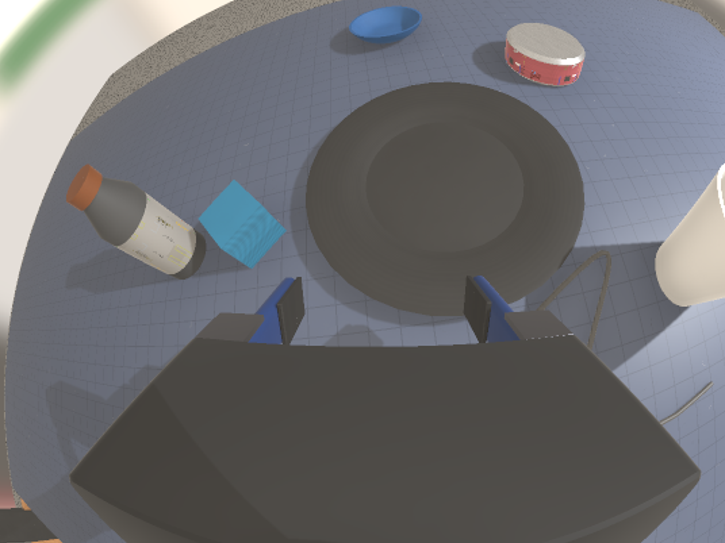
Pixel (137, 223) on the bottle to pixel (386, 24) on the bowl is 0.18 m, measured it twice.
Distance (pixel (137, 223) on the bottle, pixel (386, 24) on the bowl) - 0.18 m.
